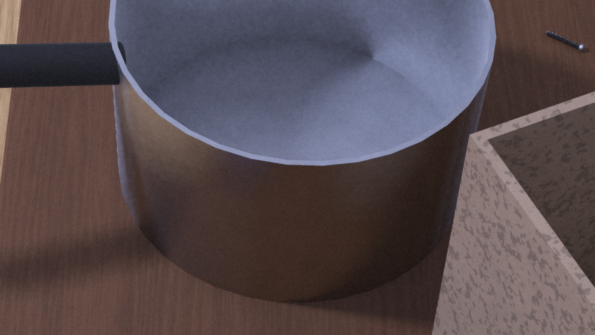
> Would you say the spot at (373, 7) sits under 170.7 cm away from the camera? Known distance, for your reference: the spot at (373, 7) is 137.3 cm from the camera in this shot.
yes
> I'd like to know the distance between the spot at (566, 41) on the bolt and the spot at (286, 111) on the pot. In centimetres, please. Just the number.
23.3
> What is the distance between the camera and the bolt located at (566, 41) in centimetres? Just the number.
143.5
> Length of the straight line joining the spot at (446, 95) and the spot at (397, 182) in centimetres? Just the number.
18.6
